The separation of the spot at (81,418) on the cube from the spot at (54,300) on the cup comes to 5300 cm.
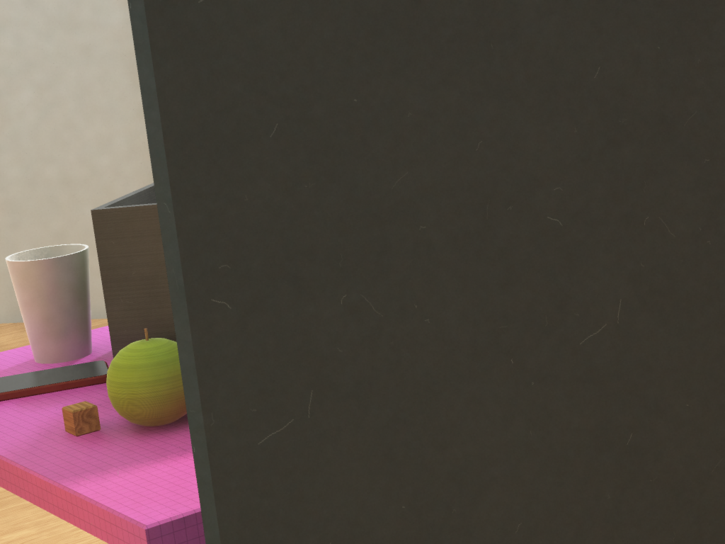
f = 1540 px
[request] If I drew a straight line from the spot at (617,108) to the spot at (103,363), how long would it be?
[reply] It comes to 63.4 cm.
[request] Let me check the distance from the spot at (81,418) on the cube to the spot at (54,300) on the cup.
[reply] That 5300 cm doesn't fit this picture. I'd estimate 28.8 cm.
